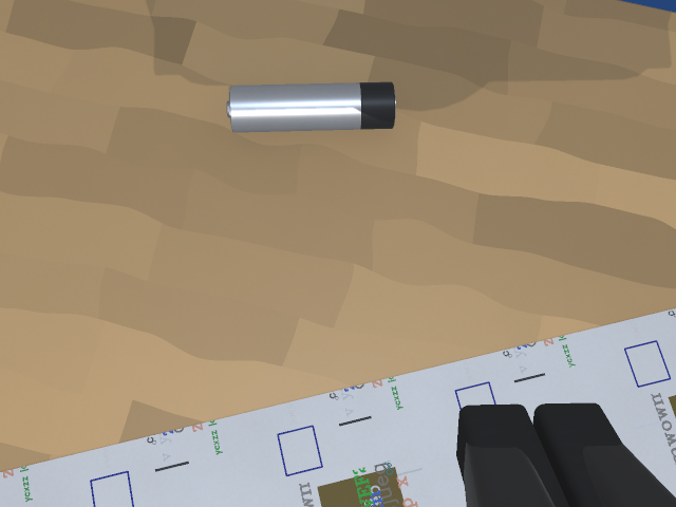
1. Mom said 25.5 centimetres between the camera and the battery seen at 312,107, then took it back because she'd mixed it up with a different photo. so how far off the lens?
22.9 centimetres
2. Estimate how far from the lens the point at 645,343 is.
22.4 centimetres
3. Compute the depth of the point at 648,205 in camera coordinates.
23.7 centimetres
